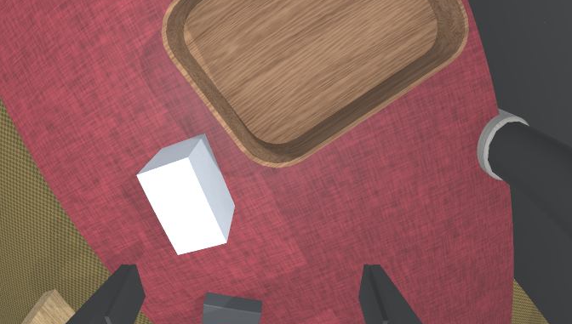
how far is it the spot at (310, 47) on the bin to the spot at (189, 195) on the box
approximately 20.1 cm
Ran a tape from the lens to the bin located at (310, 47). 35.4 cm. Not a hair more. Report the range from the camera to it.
35.4 cm
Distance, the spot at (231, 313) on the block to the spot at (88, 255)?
approximately 151.4 cm
